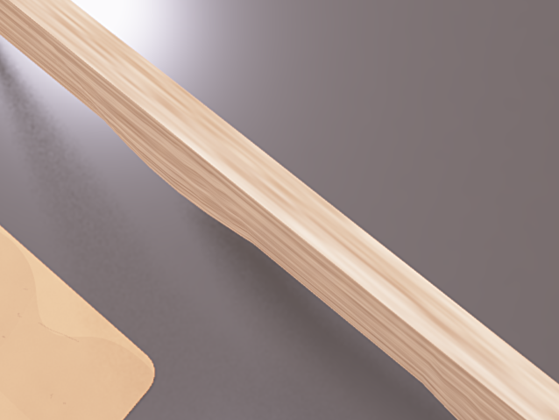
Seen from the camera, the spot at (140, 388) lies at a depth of 54 cm.
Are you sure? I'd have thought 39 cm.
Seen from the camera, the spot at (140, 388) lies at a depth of 54 cm.
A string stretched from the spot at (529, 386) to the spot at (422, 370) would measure 7 cm.
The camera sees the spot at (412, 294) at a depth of 29 cm.
